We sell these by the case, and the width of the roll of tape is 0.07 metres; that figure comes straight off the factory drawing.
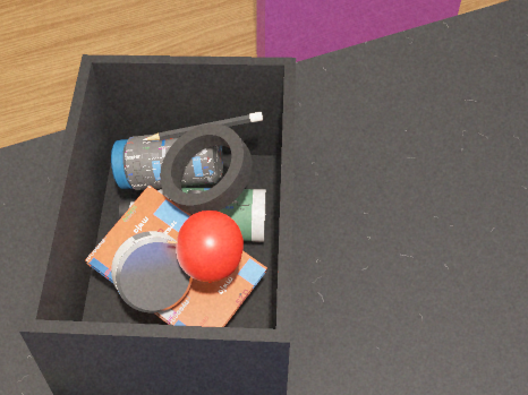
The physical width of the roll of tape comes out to 0.07 metres.
